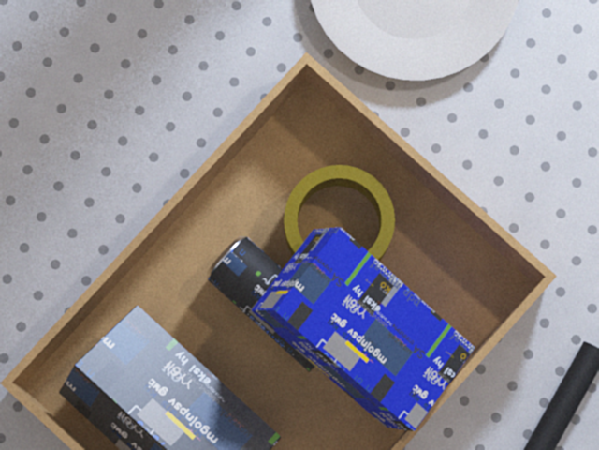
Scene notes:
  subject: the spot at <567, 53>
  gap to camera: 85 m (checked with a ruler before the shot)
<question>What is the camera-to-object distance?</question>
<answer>About 1.88 m, going by the photo. Is 85 m a typo?</answer>
